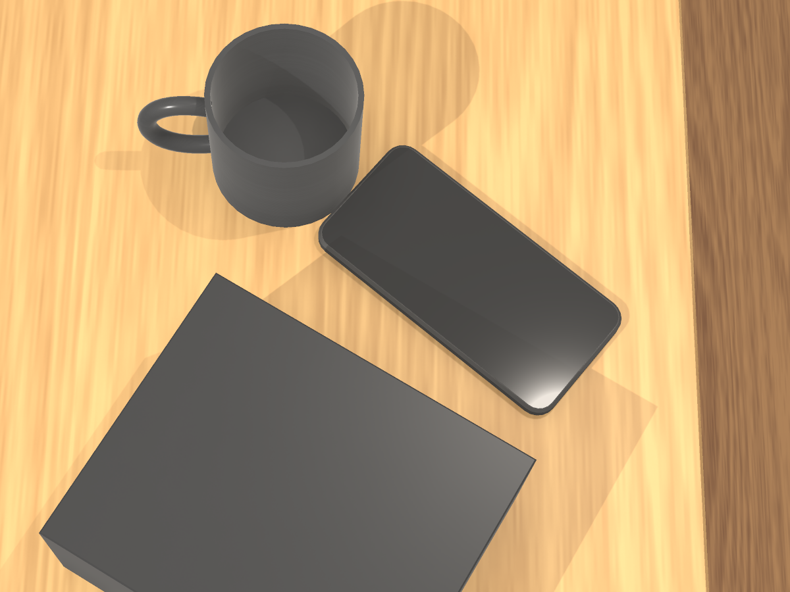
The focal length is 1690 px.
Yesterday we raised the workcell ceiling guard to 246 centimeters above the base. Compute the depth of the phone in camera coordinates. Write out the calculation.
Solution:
Physical size ≈ 15.9 cm
Opposite edges: (355, 186), (585, 369)
Size in the image = √((585 − 355)² + (369 − 186)²) = 294 px
Distance = focal length × physical size / size in the image = 1690 × 15.9 / 294 = 91.4 cm
